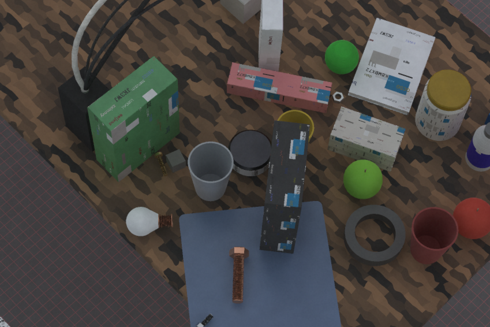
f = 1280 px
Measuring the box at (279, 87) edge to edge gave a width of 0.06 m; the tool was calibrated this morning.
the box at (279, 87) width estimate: 0.06 m
